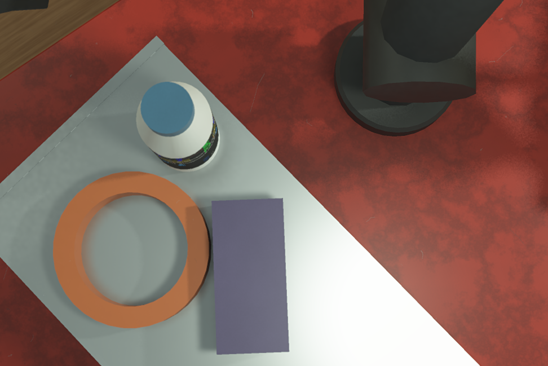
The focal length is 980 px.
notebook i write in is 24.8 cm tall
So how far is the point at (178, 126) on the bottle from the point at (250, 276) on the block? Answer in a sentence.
The segment joining the point at (178, 126) on the bottle and the point at (250, 276) on the block has a length of 12.9 cm.

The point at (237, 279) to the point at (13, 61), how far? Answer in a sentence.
As the crow flies, the point at (237, 279) to the point at (13, 61) is 109.8 cm.

